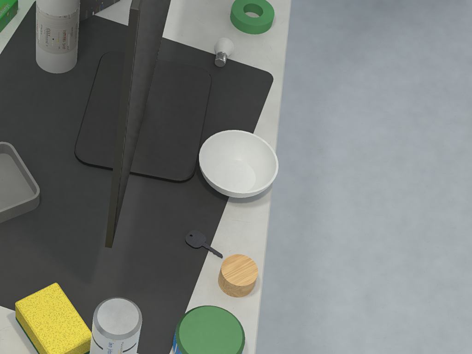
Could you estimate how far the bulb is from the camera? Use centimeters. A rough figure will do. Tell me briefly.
Approximately 152 cm.
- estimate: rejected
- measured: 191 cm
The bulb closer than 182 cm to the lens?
no
